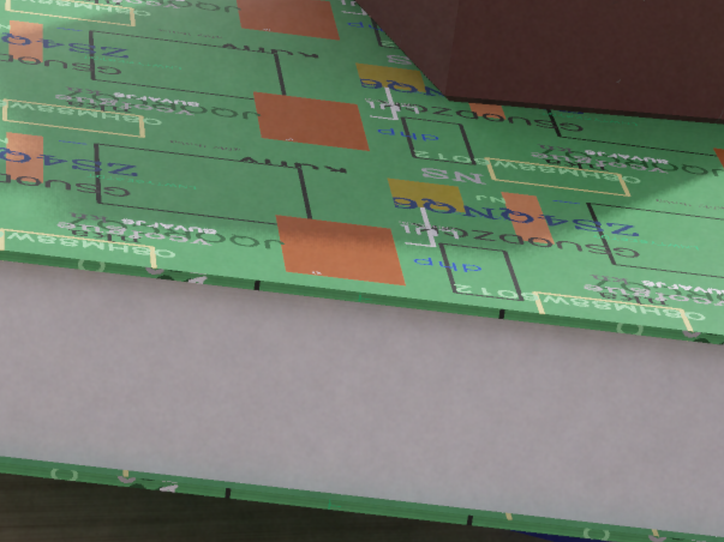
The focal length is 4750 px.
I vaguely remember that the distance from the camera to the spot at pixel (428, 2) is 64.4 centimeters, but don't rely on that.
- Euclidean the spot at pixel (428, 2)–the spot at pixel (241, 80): 2.6 centimeters
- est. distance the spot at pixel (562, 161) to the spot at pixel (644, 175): 0.9 centimeters
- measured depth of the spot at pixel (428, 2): 53.6 centimeters
